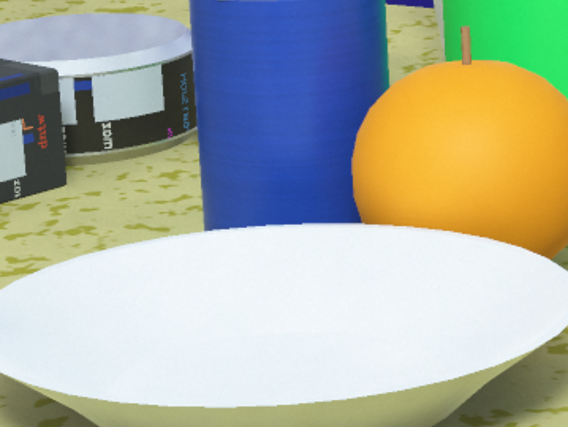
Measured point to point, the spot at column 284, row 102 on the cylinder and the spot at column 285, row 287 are 2.6in apart.
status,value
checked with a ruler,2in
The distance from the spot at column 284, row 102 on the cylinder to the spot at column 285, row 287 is 2in.
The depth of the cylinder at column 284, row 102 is 25in.
